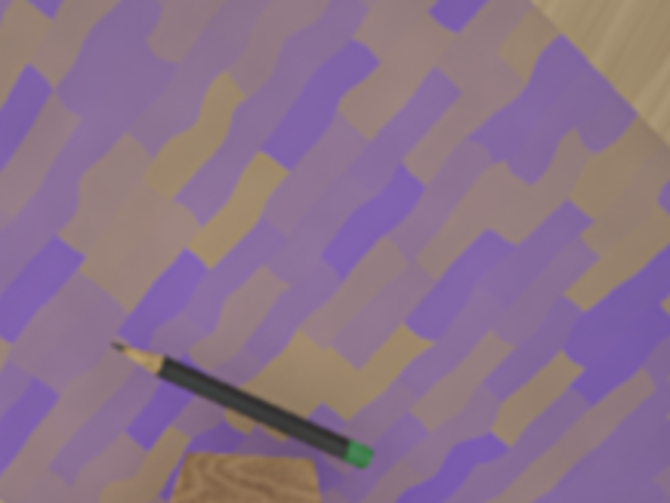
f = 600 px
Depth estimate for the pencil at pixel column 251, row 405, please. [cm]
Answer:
~21.2 centimetres
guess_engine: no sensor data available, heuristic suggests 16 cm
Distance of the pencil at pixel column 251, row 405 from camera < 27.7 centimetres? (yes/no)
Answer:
Yes
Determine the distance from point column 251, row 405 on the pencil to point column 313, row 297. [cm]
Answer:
~4.6 centimetres
